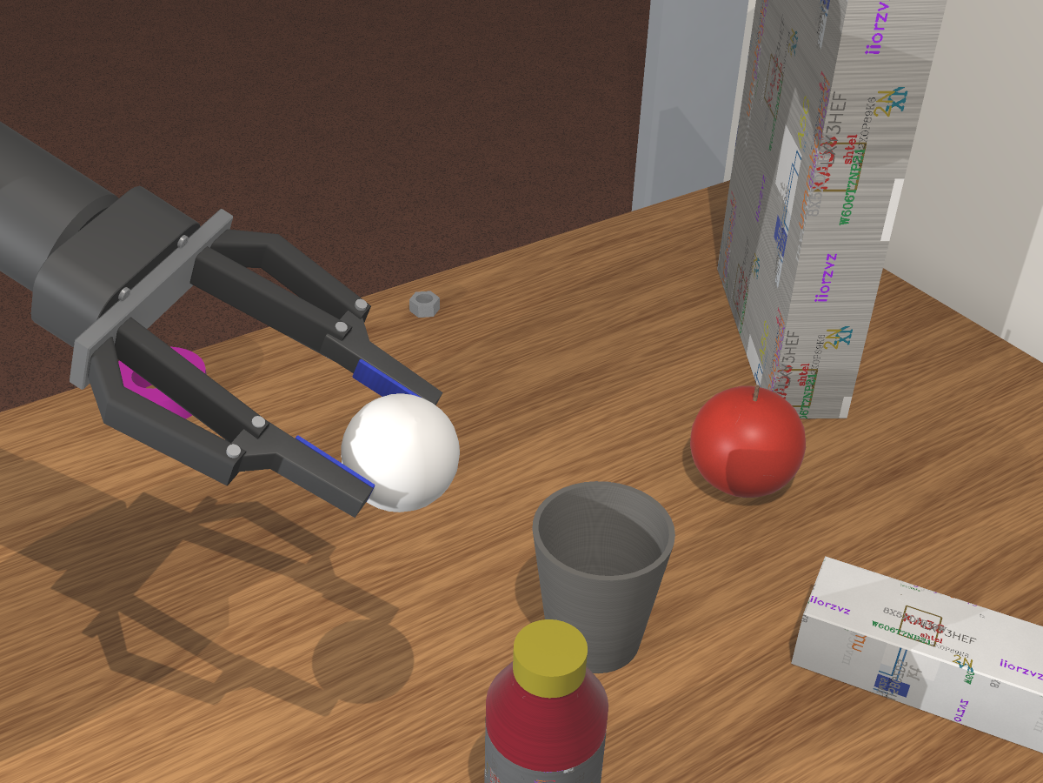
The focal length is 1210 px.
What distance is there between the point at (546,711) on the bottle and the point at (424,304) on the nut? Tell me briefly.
Looks like 443 mm.
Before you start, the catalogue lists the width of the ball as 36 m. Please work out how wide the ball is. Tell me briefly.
36 m can't be right. It looks like about 36 mm.
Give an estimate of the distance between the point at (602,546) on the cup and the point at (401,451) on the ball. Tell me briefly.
About 246 mm, straight-line.
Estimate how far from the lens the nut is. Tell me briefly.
About 880 mm from the camera.
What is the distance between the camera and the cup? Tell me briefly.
It's roughly 642 mm from the lens.
